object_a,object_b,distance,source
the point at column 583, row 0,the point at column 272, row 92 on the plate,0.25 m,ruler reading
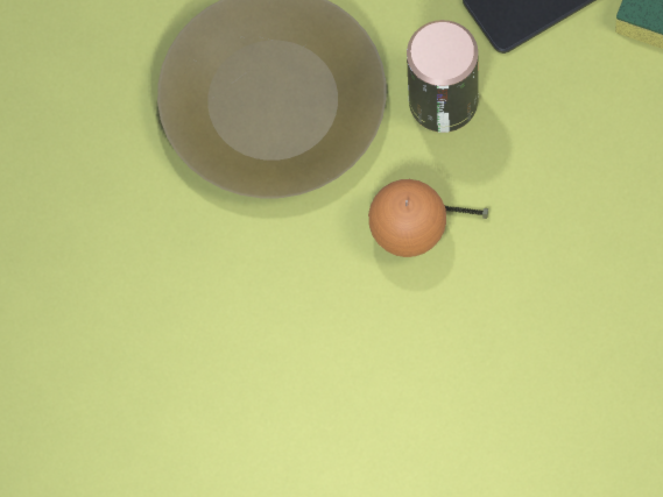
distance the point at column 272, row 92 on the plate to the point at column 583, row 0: 0.25 m
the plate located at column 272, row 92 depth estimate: 2.84 m
